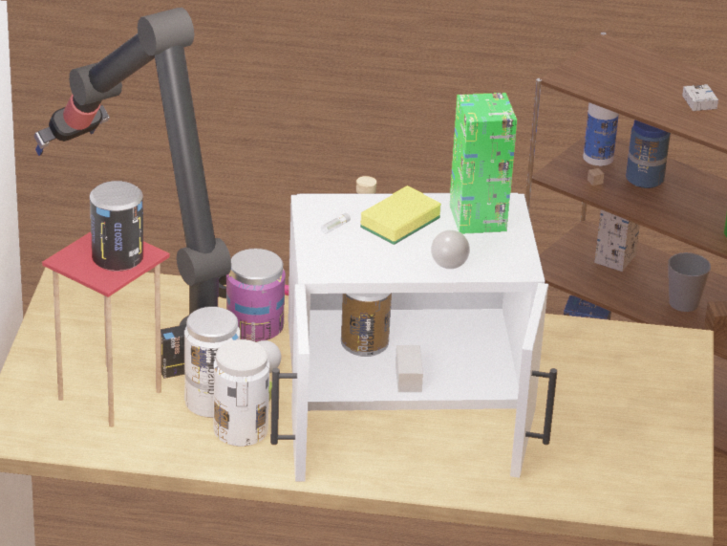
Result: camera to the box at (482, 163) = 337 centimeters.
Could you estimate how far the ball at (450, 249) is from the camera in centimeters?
332
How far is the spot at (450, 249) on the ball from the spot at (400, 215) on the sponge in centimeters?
13
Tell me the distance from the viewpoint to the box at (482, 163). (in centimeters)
337
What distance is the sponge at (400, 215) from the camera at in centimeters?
342
